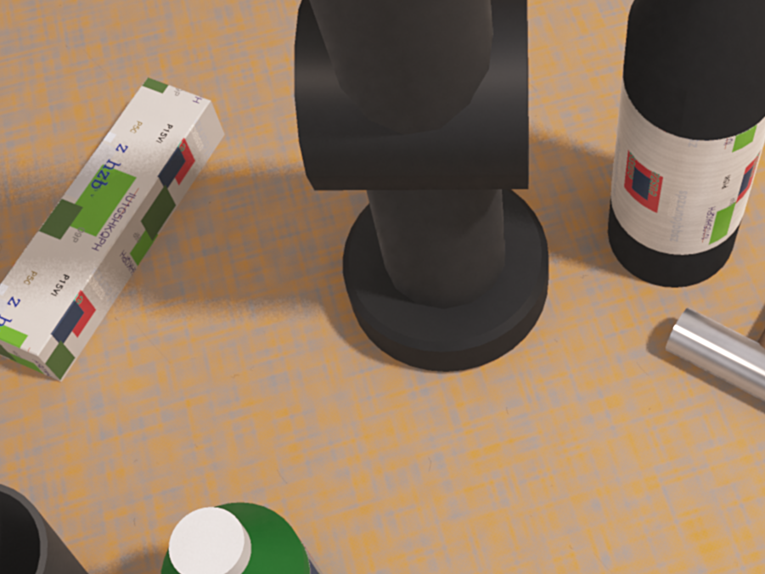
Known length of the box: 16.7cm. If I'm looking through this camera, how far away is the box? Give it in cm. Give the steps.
Physical size ≈ 16.7 cm (your figure)
Edge pixels: (12, 359), (189, 93)
Size in pixels = √((189 - 12)² + (359 - 93)²) = 320 px
Focal length ≈ 1200 px
Depth = focal length · physical size / size in pixels = 1200 · 16.7 / 320 = 62.6 cm
